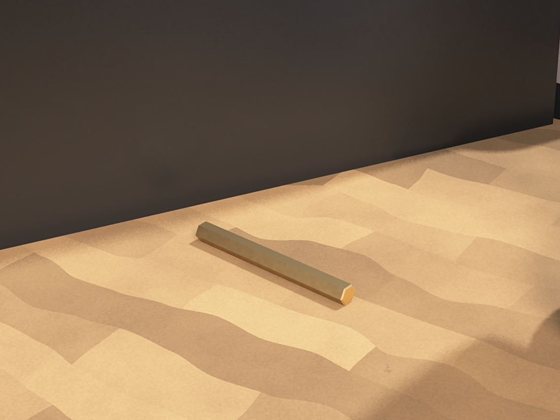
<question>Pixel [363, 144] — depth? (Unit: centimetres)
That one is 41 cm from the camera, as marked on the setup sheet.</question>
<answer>41 cm</answer>
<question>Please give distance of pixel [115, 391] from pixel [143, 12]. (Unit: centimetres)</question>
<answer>12.1 cm</answer>
